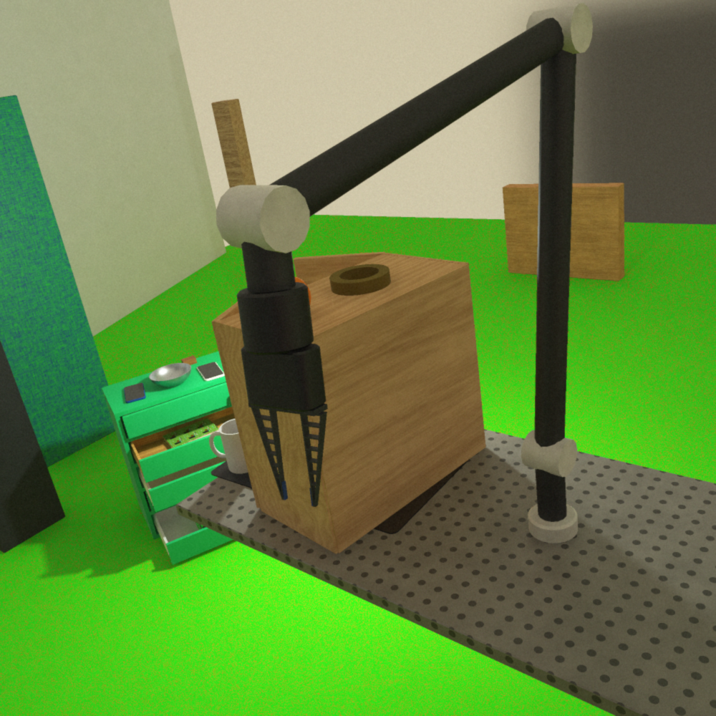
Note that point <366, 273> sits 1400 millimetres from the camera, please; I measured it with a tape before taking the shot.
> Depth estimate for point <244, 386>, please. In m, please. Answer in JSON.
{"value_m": 1.31}
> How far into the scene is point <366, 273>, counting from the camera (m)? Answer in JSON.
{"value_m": 1.4}
